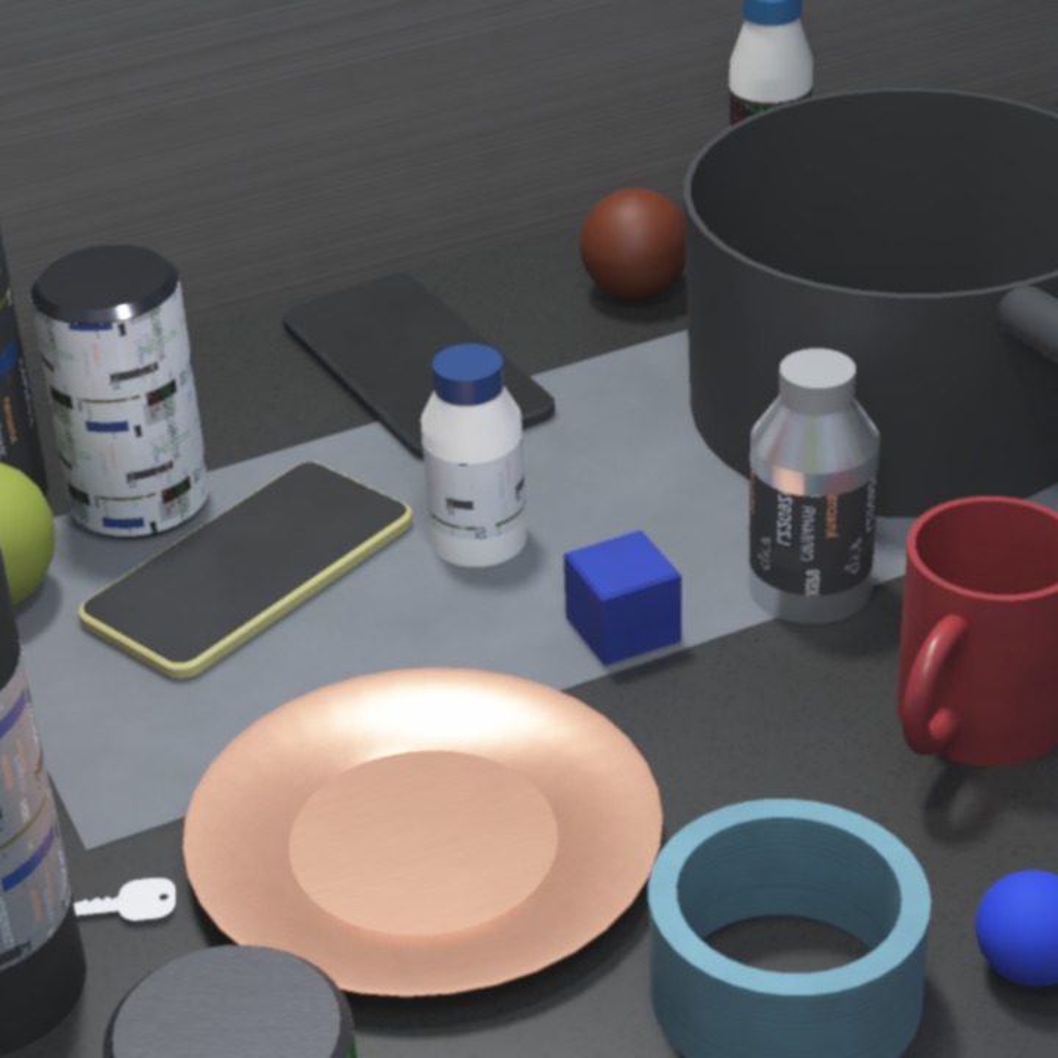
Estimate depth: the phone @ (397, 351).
1.205 m
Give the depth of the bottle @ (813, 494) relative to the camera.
0.976 m
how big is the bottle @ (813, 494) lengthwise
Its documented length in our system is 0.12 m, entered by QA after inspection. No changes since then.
0.12 m
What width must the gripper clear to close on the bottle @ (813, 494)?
0.052 m
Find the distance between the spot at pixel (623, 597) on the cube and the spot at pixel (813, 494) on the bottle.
0.089 m
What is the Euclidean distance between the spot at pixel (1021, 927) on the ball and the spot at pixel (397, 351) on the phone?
0.5 m
